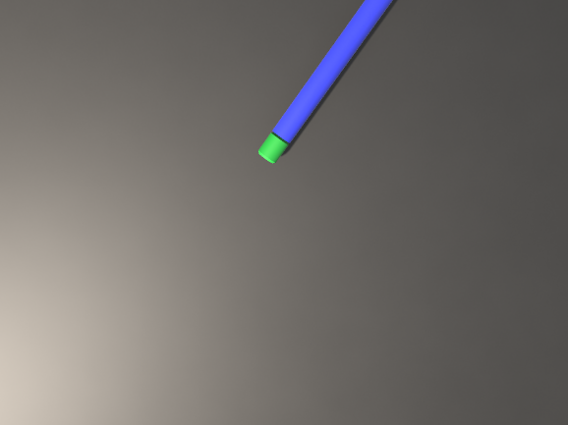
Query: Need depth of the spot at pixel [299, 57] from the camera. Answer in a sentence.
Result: Along the camera's viewing axis, the spot at pixel [299, 57] is 22.5 cm out.
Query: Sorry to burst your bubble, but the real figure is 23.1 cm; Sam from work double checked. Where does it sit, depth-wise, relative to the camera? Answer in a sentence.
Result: Along the camera's viewing axis, the spot at pixel [299, 57] is 23.1 cm out.
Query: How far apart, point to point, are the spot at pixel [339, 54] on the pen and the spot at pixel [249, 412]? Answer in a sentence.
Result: In the real scene, the spot at pixel [339, 54] on the pen and the spot at pixel [249, 412] are separated by 17.2 cm, point to point.
